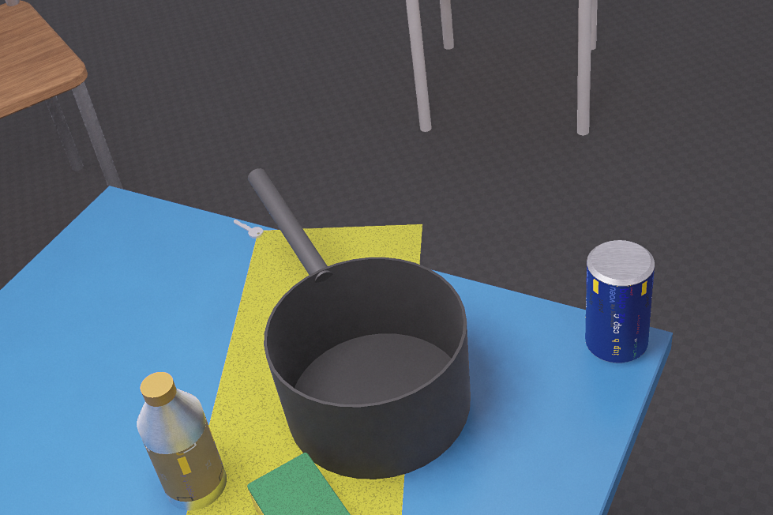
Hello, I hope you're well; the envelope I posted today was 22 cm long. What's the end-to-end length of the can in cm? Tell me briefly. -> Probably 13.2 cm.
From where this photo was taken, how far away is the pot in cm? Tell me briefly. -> Roughly 111.2 cm from the viewpoint.
